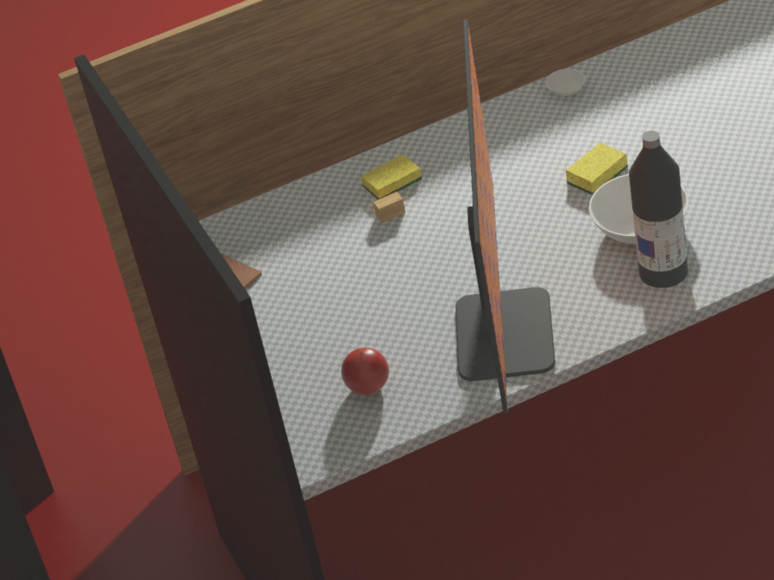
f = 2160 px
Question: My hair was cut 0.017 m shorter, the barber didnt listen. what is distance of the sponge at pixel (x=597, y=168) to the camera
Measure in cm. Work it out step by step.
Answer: Actual size ≈ 11.2 cm
Edges: (575, 186), (618, 150)
Size in pixels = √((618 − 575)² + (186 − 150)²) = 56 px
Distance = focal length × actual size / size in pixels = 2160 × 11.2 / 56 = 432.0 cm
